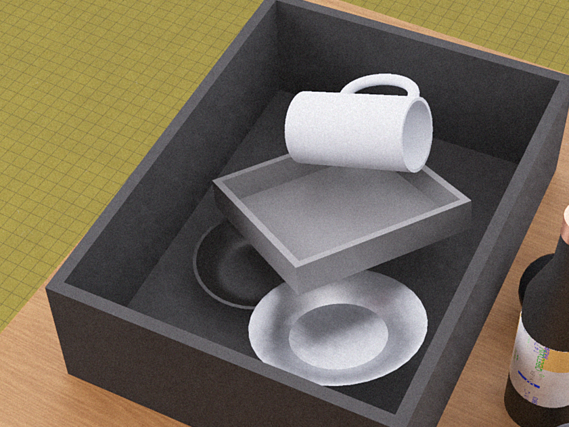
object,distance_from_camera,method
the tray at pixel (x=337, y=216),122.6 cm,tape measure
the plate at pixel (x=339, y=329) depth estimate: 114.8 cm
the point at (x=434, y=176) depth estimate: 121.7 cm
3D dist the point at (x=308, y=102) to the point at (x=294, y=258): 18.1 cm
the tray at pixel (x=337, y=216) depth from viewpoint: 122.6 cm
